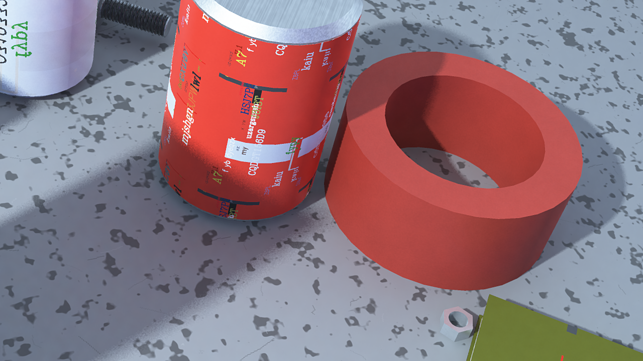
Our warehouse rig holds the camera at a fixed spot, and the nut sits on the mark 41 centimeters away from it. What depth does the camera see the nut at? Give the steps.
Depth ~ 41.0 cm, as given
There's nothing to calculate: the depth is 41.0 cm.
